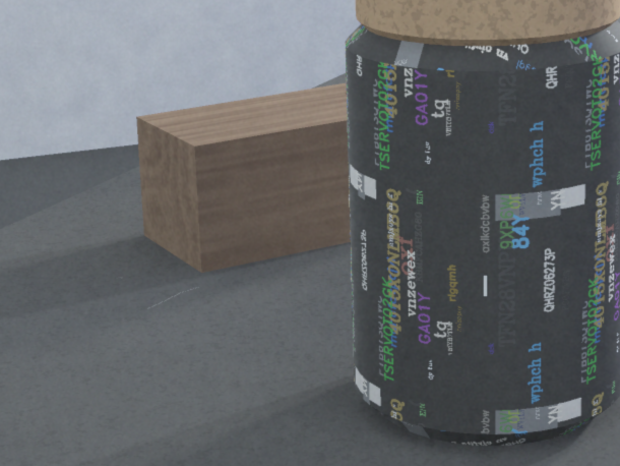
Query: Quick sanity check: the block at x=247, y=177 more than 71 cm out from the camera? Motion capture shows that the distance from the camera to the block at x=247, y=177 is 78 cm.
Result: Yes
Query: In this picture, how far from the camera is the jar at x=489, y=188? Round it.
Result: 56 cm
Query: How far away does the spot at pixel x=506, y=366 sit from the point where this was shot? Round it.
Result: 58 cm
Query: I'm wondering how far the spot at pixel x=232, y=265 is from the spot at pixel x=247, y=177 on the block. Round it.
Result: 4 cm
